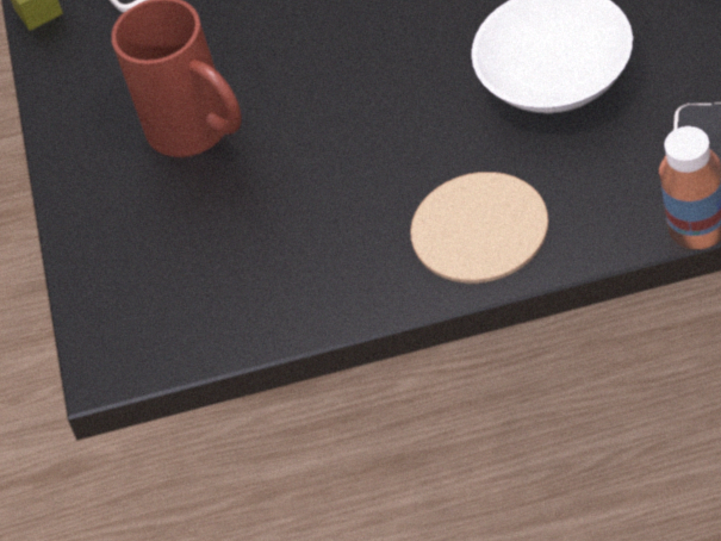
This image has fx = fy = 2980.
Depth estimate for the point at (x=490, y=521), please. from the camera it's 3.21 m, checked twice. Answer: 3.21 m
